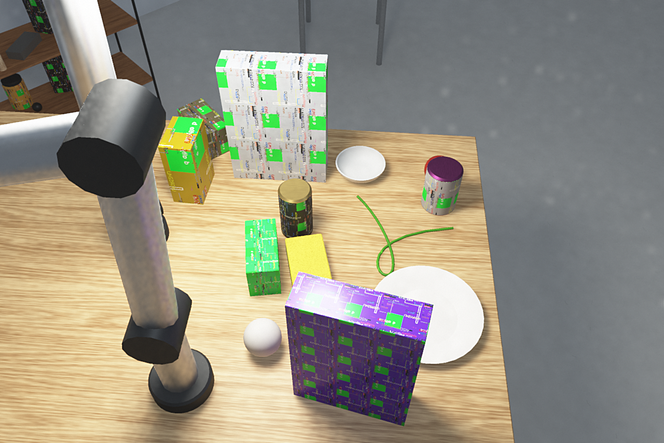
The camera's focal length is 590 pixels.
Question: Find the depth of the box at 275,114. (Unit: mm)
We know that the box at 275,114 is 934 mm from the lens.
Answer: 934 mm.

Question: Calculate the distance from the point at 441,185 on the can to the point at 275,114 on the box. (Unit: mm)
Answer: 289 mm.

